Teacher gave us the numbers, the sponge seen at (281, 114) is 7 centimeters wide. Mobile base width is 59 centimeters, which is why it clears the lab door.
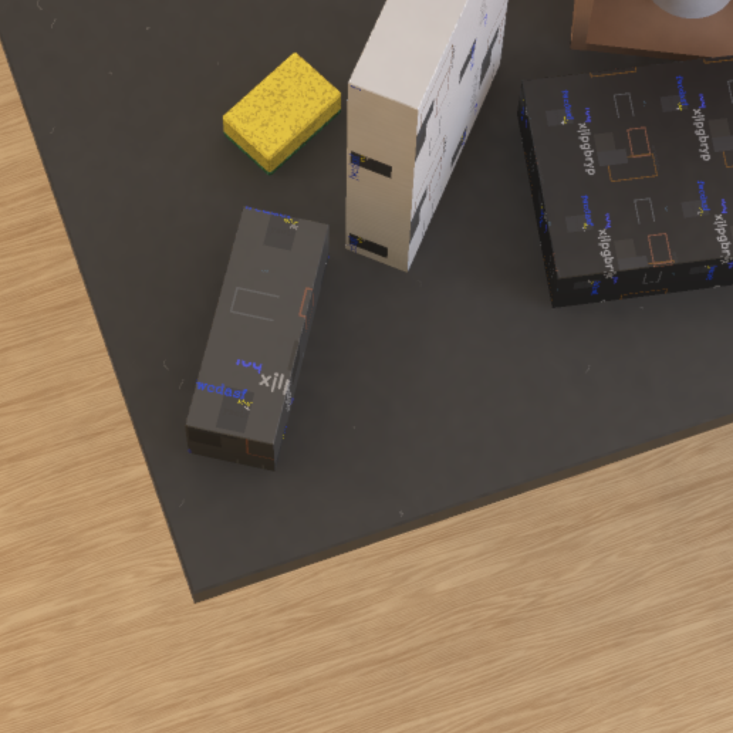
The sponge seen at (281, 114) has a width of 7 centimeters.
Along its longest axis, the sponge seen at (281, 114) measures 10 centimeters.
